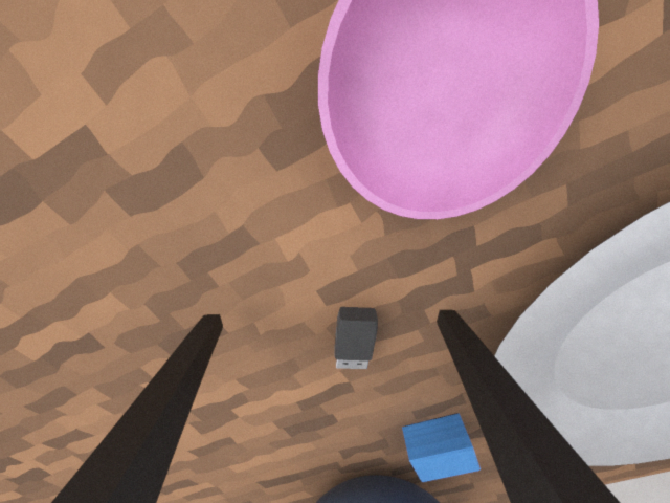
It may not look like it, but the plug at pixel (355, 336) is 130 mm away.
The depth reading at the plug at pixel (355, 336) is 130 mm.
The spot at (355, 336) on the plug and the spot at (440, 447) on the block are 103 mm apart.
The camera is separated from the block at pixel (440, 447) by 166 mm.
